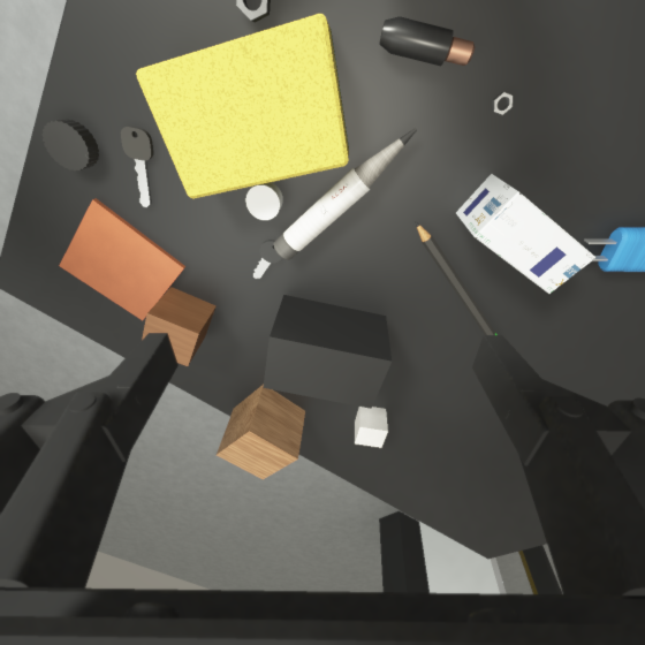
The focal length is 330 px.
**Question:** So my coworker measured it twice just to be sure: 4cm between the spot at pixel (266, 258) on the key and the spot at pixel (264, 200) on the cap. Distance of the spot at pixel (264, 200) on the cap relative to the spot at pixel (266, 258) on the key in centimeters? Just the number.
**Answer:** 4

